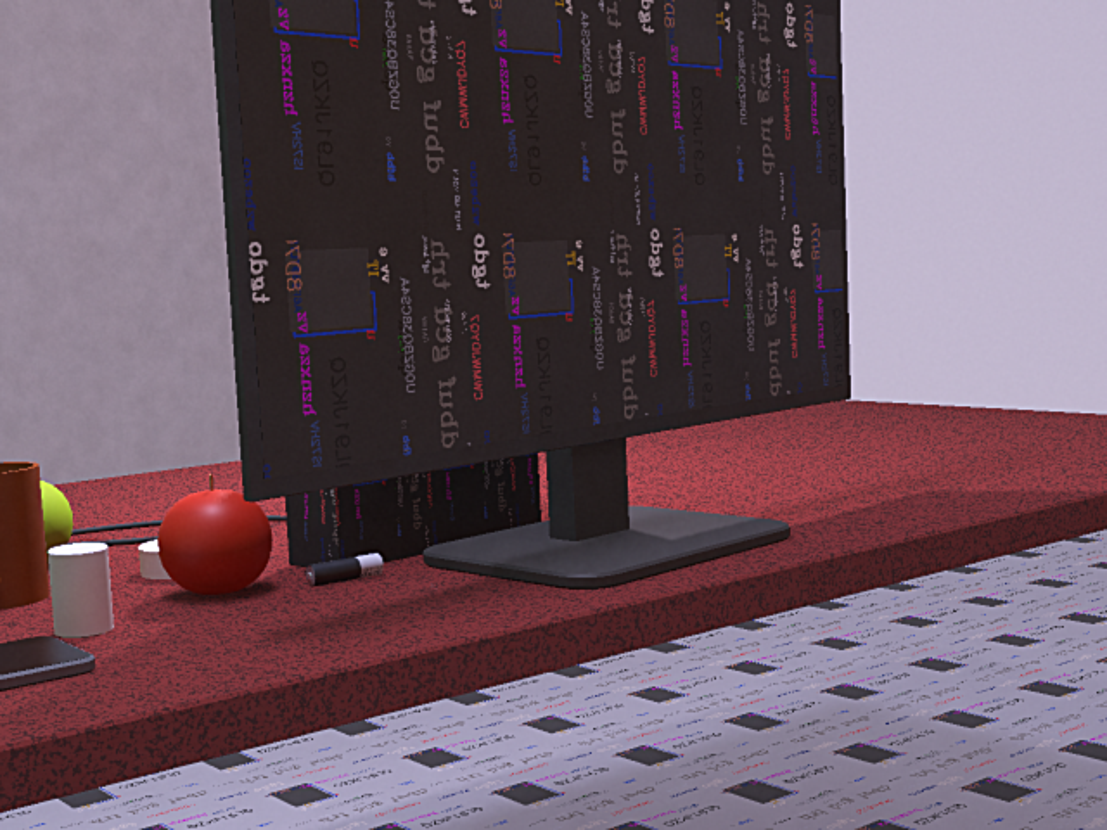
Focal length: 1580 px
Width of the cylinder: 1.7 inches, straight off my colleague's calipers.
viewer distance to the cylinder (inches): 48.8
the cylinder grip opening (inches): 1.7
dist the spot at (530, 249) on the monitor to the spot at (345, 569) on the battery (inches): 13
